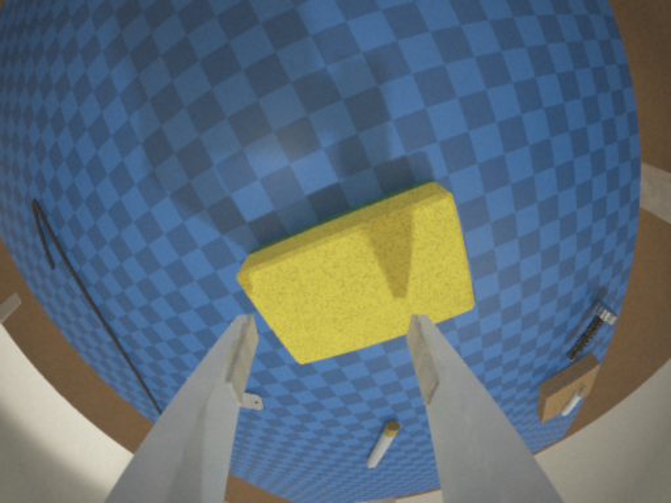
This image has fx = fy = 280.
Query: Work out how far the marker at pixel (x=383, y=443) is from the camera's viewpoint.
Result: The range from the camera to the marker at pixel (x=383, y=443) is 236 millimetres.
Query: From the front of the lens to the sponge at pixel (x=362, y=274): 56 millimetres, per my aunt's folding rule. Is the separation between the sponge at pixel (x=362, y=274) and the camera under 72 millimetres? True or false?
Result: true
